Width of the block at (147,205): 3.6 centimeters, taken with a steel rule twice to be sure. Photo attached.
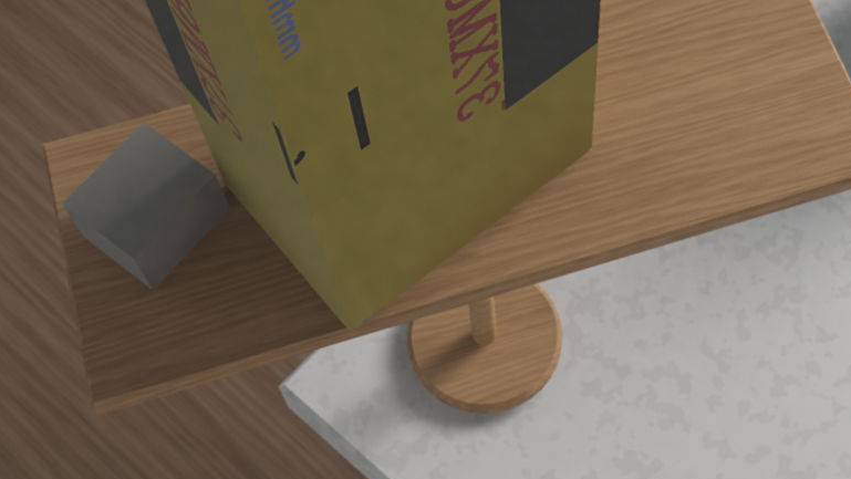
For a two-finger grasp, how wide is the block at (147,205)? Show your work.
Real size ≈ 3.6 cm (as stated)
So the width is 3.6 cm.
